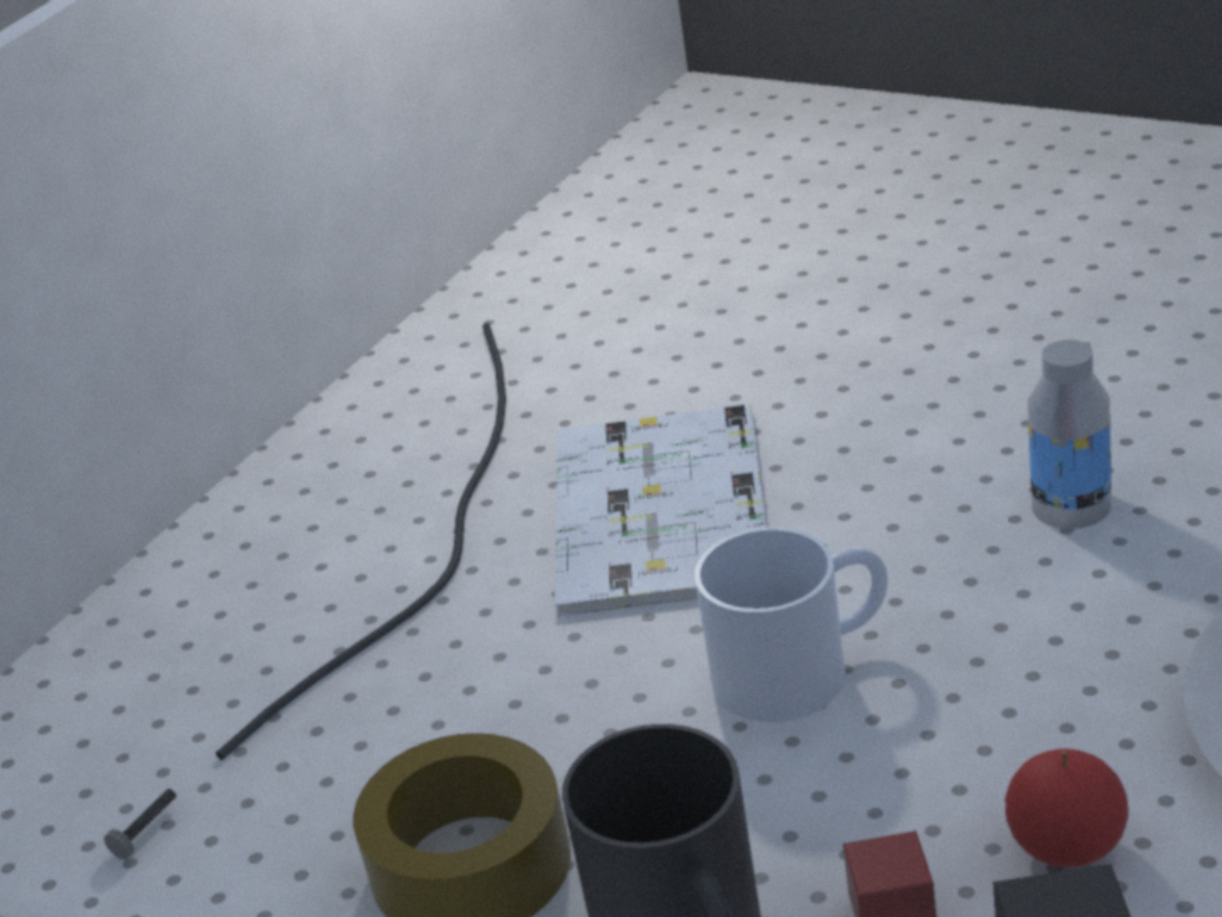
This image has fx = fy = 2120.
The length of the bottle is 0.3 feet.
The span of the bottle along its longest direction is 0.3 feet.
